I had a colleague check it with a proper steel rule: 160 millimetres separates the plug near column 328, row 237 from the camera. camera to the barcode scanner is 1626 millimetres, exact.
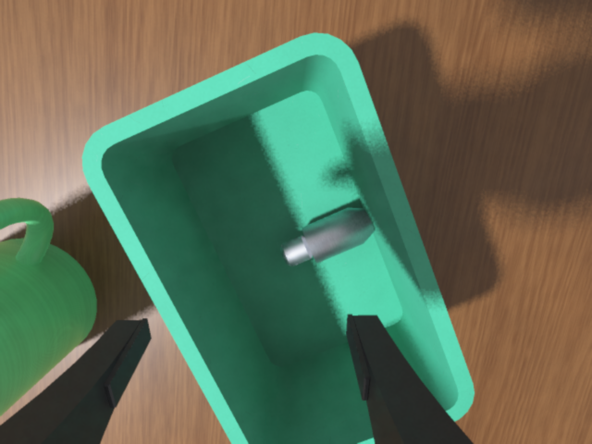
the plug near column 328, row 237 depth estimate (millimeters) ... 160
